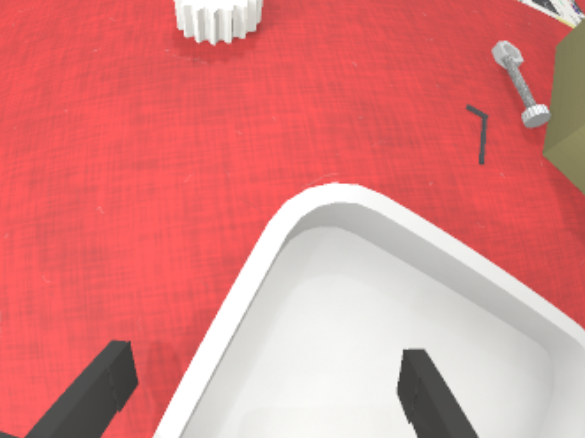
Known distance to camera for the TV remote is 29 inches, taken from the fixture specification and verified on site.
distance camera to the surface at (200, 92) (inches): 6.5
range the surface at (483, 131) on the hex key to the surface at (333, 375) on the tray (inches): 6
